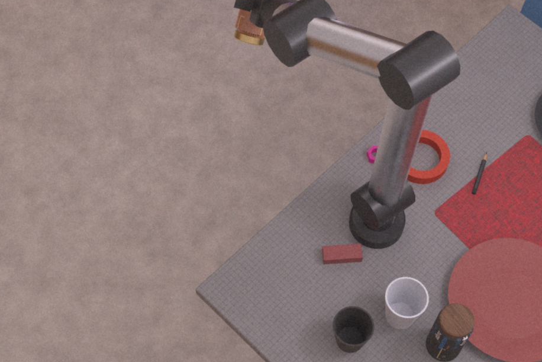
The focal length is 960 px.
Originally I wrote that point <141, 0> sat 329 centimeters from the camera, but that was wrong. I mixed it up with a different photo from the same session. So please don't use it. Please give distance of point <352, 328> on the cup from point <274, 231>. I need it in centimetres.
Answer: 24
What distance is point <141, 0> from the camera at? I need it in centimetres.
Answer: 317
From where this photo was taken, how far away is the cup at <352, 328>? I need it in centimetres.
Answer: 177
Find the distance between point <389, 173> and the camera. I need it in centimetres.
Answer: 161
